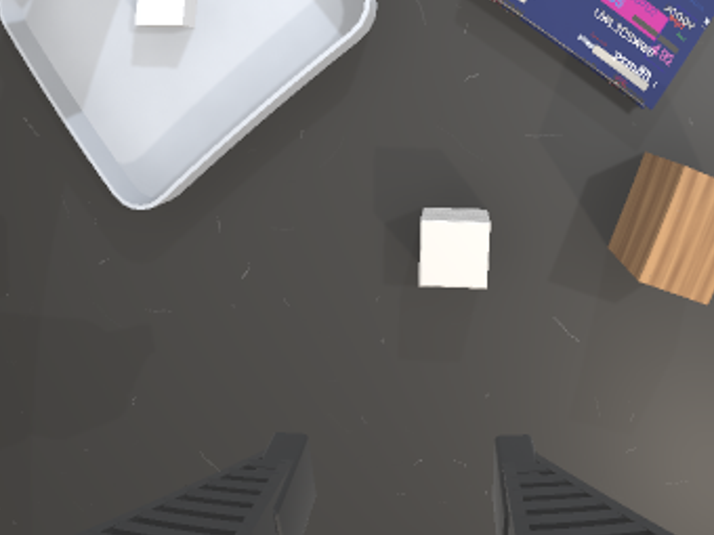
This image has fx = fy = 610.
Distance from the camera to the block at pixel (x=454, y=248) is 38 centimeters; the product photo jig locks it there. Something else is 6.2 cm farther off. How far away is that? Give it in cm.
That would be 44.2 cm.

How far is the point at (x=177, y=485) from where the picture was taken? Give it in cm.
Along the camera's viewing axis, the point at (x=177, y=485) is 53.3 cm out.

